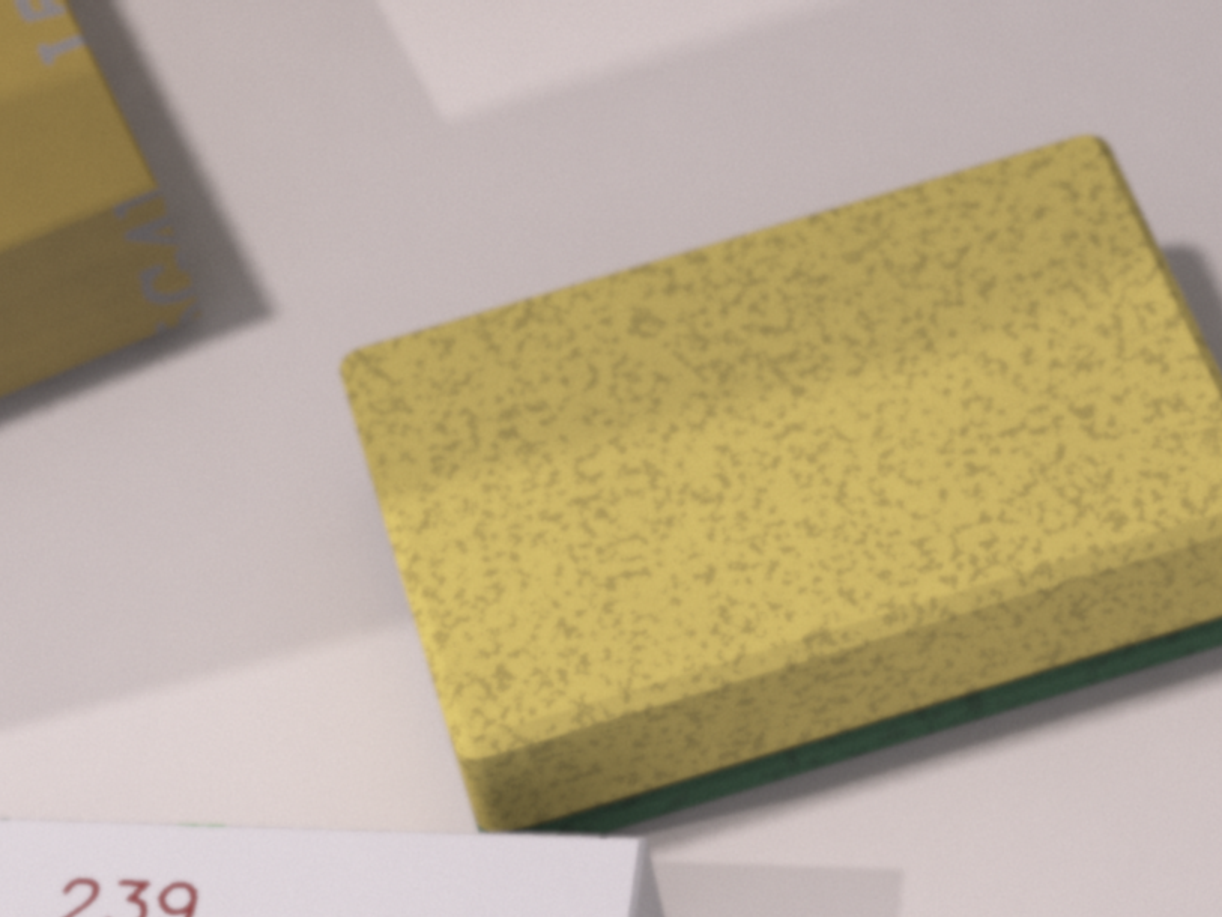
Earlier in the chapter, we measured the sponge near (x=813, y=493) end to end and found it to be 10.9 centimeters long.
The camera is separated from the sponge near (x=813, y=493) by 50.4 centimeters.
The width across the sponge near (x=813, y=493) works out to 7.4 centimeters.
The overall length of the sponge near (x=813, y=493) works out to 10.9 centimeters.
